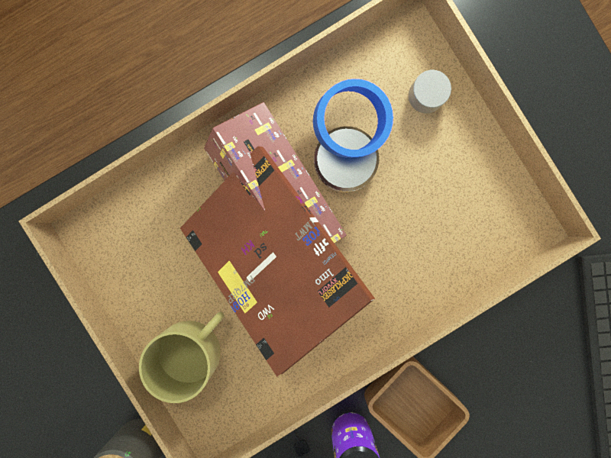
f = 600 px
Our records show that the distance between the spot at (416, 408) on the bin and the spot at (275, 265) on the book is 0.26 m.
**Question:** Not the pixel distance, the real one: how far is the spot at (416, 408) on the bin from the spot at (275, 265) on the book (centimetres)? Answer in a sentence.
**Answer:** I'll go with the given 26 centimetres.

